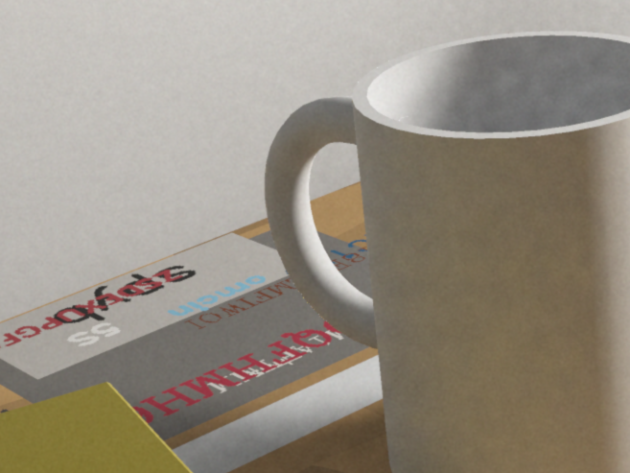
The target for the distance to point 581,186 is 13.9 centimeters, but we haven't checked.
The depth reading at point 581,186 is 34.6 centimeters.
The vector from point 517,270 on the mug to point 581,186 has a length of 2 centimeters.
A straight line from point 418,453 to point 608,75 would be 8.8 centimeters long.
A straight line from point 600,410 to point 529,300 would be 2.8 centimeters long.
